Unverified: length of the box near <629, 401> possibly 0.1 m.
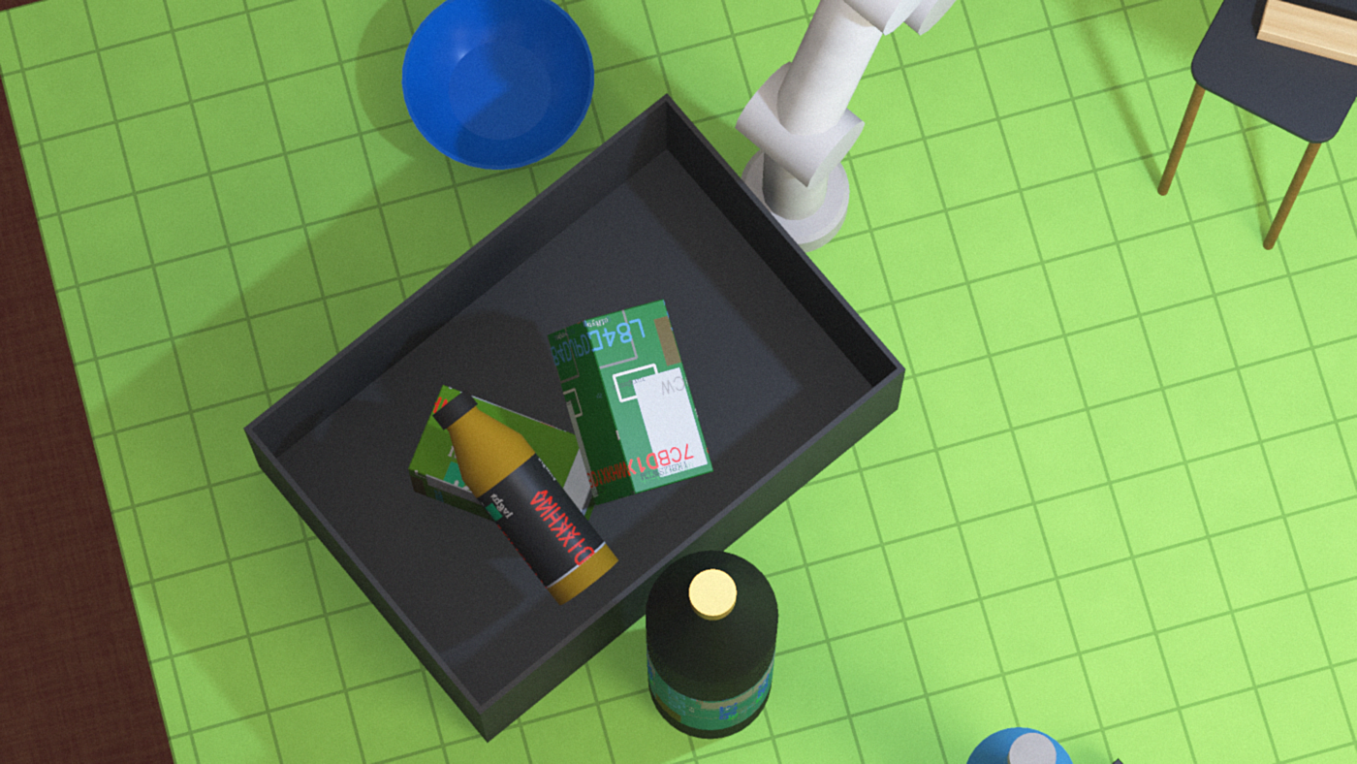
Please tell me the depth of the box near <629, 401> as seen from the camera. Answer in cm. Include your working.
True size ≈ 12.3 cm
Edge pixels: (604, 315), (654, 487)
Size in pixels = sqrt((654 - 604)^2 + (487 - 315)^2) = 179 px
Focal length ≈ 4580 px
Depth = focal length * true size / size in pixels = 4580 * 12.3 / 179 = 314.7 cm
